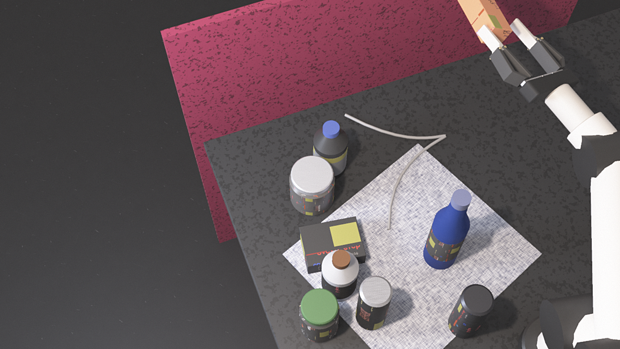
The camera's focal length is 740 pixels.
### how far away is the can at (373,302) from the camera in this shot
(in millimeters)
Approximately 1166 mm

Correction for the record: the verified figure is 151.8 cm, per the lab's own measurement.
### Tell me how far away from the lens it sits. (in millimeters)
1518 mm

